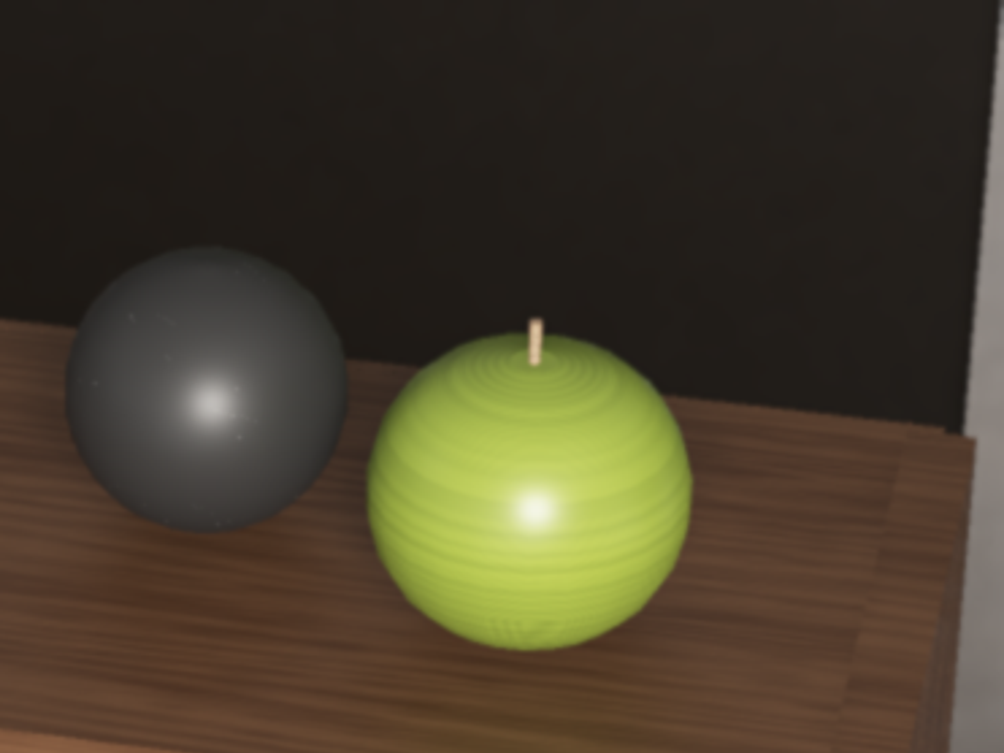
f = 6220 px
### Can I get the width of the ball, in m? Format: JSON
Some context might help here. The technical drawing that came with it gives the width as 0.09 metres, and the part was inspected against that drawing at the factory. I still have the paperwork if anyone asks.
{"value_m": 0.09}

